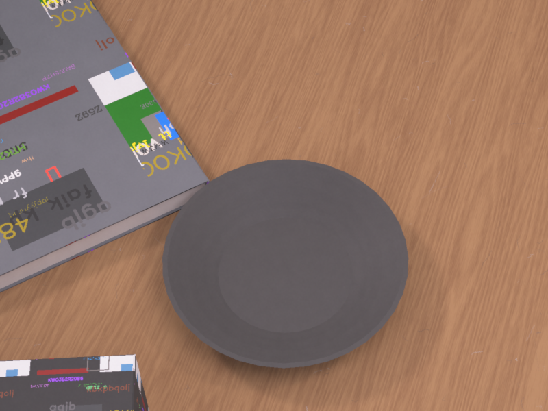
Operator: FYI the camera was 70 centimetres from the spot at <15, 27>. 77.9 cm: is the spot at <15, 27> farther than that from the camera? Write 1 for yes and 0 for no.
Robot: 0
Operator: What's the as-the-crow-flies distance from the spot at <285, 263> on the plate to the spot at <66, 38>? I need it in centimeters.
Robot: About 19.5 cm
